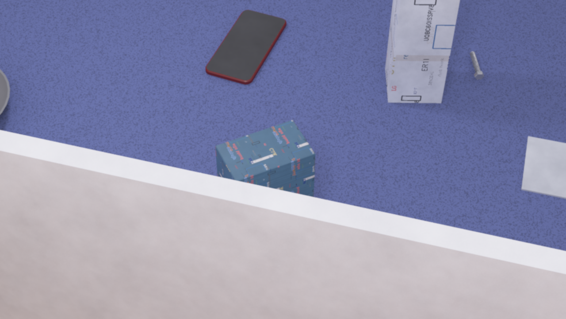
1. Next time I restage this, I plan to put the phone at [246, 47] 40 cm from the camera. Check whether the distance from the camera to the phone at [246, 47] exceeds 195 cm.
nope
